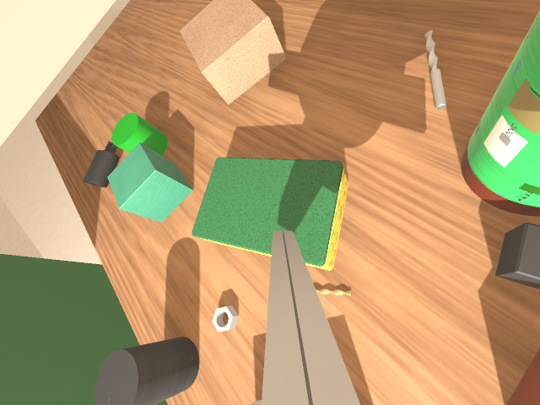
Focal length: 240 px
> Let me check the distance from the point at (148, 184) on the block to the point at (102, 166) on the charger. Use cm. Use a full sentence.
The straight-line distance between the point at (148, 184) on the block and the point at (102, 166) on the charger is 14 centimetres.
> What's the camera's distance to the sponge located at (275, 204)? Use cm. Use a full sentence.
The distance from the camera to the sponge located at (275, 204) is 16.4 centimetres.
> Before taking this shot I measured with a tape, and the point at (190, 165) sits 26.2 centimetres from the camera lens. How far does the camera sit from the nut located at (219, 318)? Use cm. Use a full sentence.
The distance between the lens and the nut located at (219, 318) is 18.5 centimetres.
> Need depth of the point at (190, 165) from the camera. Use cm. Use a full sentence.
The z-distance from the camera to the point at (190, 165) is 26.2 centimetres.
